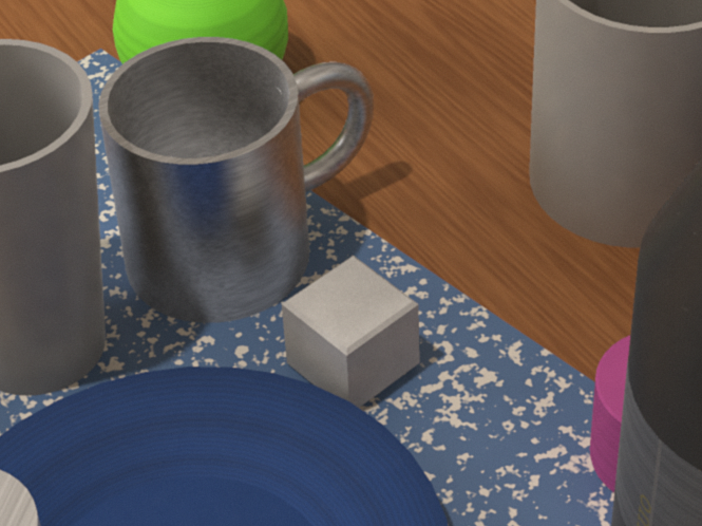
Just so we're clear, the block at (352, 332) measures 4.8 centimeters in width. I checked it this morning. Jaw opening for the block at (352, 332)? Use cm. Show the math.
Physical size ≈ 4.8 cm (your figure)
No estimate is needed, so the answer is 4.8 cm.
